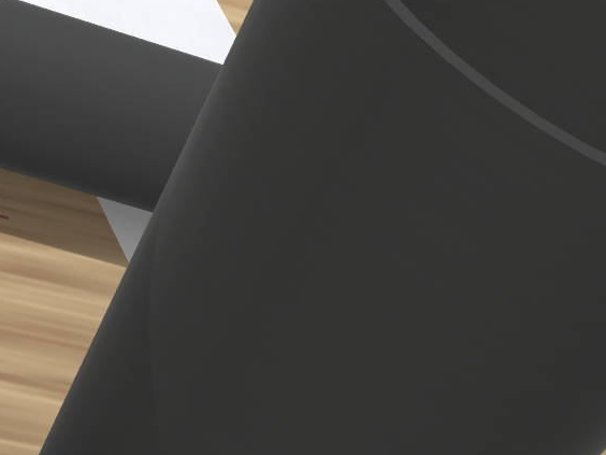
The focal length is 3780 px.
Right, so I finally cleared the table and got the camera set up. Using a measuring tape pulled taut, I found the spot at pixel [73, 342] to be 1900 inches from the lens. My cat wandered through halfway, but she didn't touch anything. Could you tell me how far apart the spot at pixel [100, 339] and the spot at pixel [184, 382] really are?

My estimate is 1 inch.

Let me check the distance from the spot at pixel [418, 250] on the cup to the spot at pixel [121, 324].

Close to 2 inches.

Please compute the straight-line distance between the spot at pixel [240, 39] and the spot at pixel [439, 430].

~2 inches

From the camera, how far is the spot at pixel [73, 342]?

1900 inches can't be right. It looks like about 21 inches.

